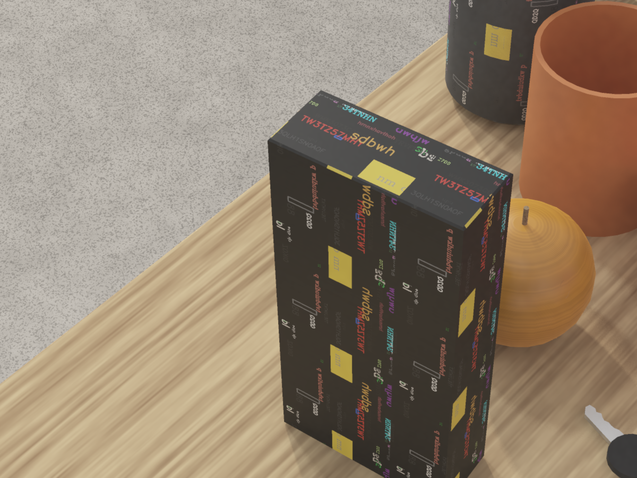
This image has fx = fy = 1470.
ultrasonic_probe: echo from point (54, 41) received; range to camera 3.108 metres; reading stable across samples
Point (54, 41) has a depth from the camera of 3.108 metres.
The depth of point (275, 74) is 3.02 metres.
